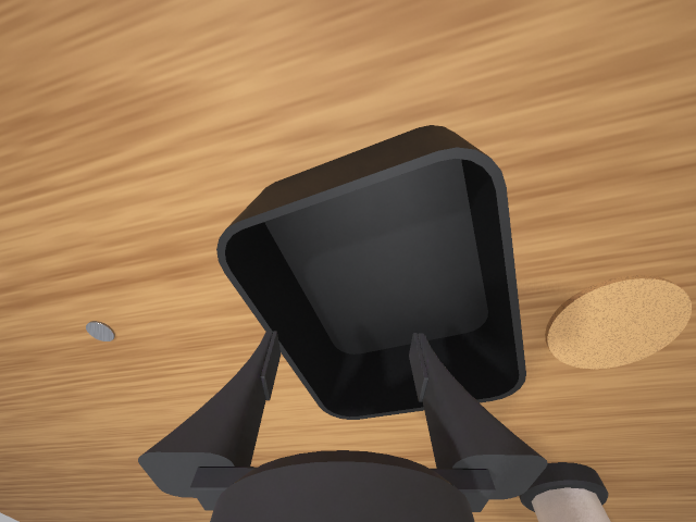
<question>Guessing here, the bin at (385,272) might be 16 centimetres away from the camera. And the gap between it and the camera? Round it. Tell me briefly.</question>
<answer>Roughly 21 centimetres.</answer>
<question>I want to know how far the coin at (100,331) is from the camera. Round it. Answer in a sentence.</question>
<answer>It's about 26 centimetres away.</answer>
